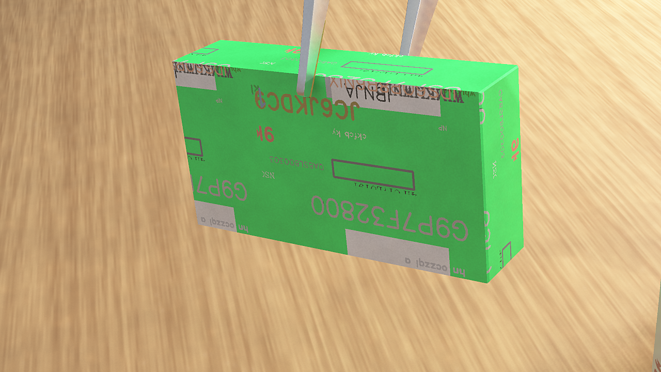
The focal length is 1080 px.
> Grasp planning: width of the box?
98mm
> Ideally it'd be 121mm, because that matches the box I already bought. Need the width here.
98mm
